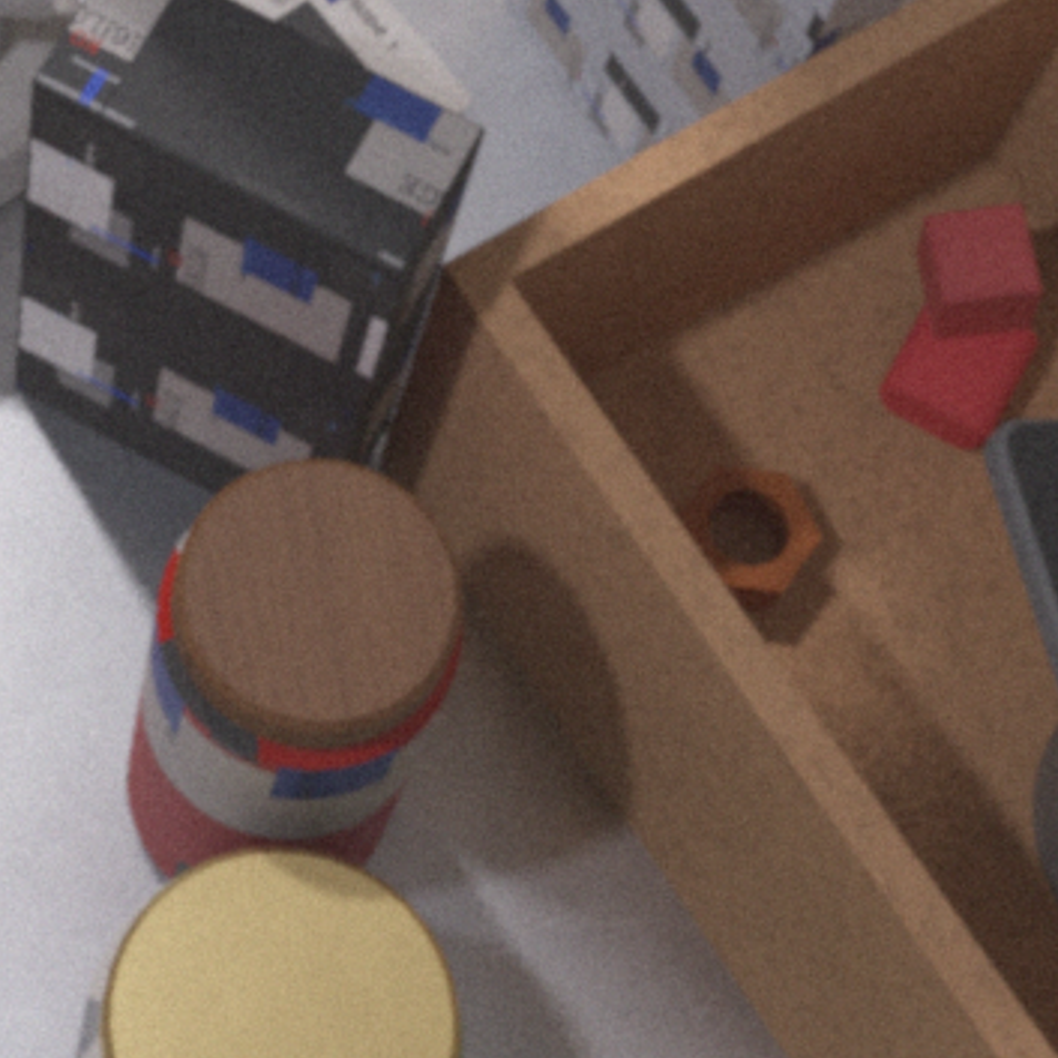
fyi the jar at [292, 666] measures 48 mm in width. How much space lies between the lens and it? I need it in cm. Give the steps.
Actual size ≈ 4.8 cm (given)
Edges: (148, 649), (442, 704)
Size in the image = √((442 − 148)² + (704 − 649)²) = 299 px
Focal length ≈ 3480 px
Distance = focal length × actual size / size in the image = 3480 × 4.8 / 299 = 55.9 cm
